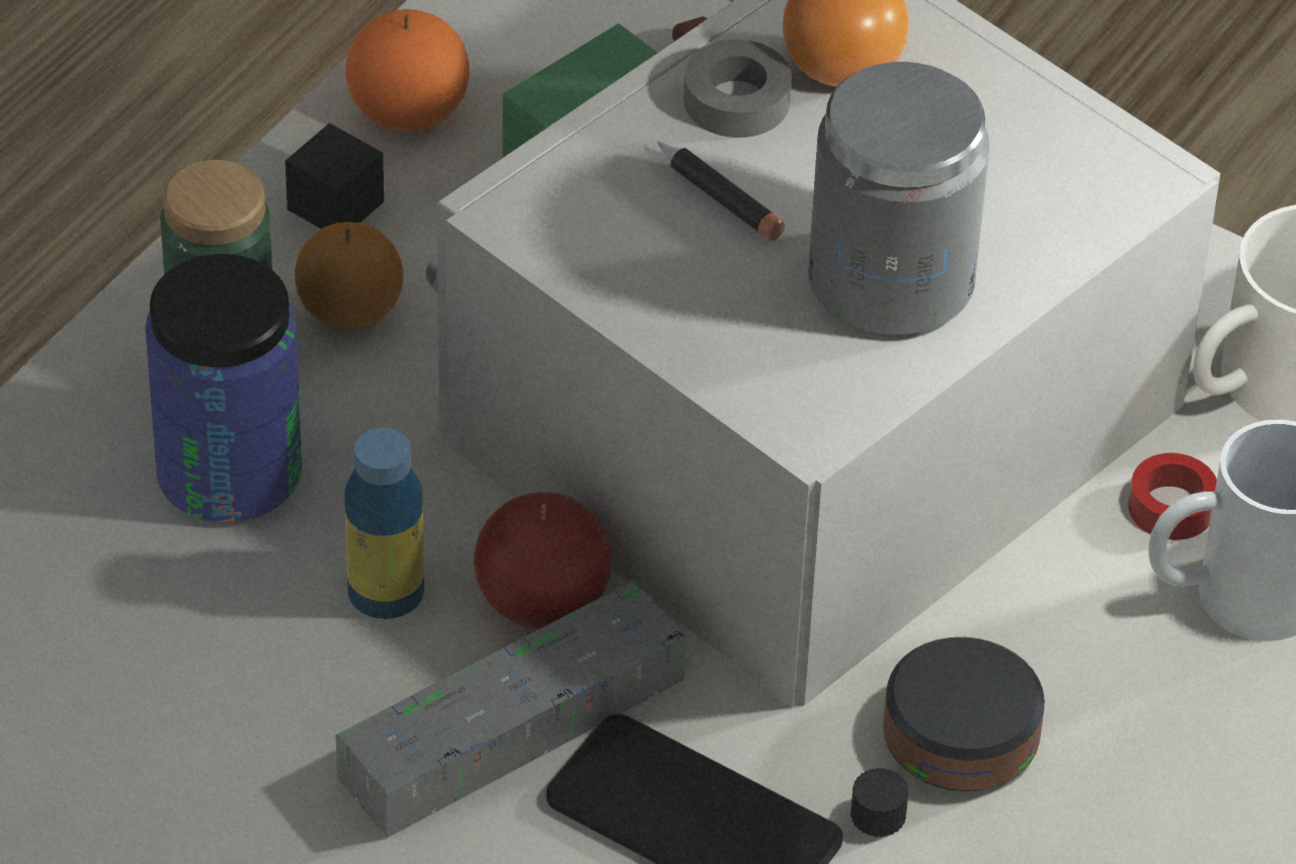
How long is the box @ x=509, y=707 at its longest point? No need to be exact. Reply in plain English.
About 0.2 m.

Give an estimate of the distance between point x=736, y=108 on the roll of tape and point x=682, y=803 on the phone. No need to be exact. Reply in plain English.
Looks like 0.4 m.

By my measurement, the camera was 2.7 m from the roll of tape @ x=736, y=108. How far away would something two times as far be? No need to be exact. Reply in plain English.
That comes to 5.4 m.

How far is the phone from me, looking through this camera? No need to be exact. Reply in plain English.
2.6 m from the camera.

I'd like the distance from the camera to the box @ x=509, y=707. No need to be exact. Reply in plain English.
2.6 m.

